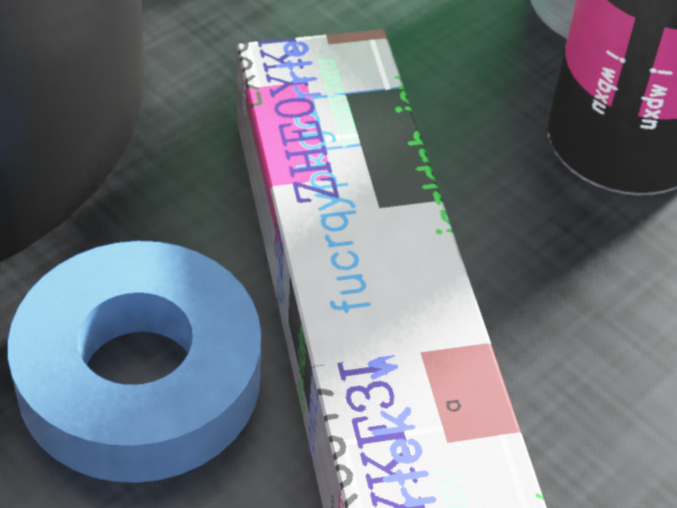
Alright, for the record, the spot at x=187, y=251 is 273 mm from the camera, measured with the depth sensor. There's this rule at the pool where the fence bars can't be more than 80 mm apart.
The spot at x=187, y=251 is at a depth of 273 mm.
